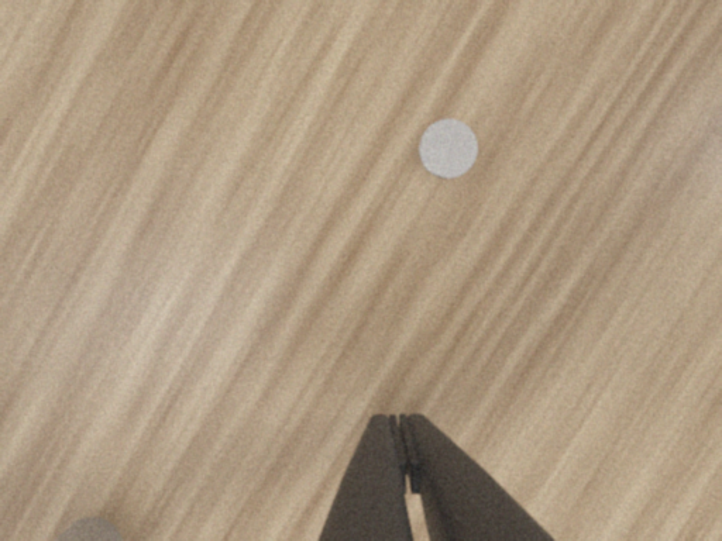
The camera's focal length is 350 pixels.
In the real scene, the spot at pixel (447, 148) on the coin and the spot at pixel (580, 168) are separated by 4 centimetres, point to point.
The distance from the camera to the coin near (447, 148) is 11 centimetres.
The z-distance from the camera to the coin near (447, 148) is 11 centimetres.
